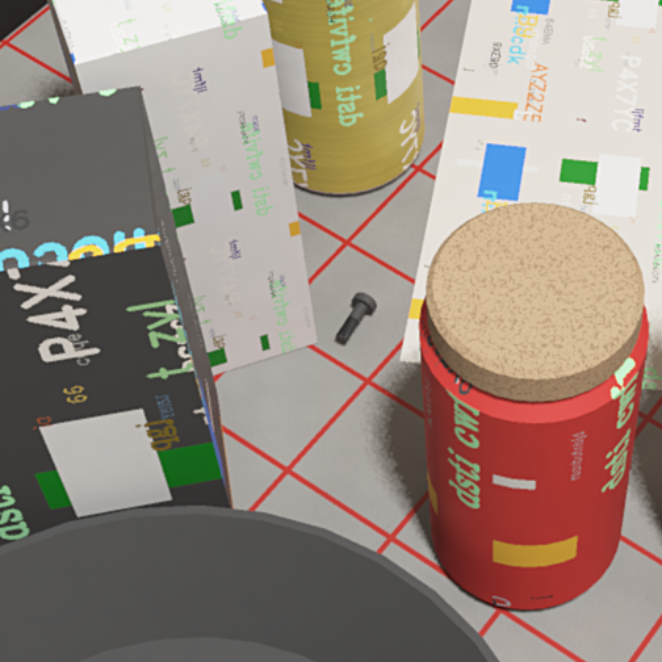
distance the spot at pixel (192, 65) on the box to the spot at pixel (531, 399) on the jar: 0.143 metres.
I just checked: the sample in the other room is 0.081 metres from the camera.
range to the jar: 0.446 metres.
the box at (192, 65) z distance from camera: 0.481 metres.
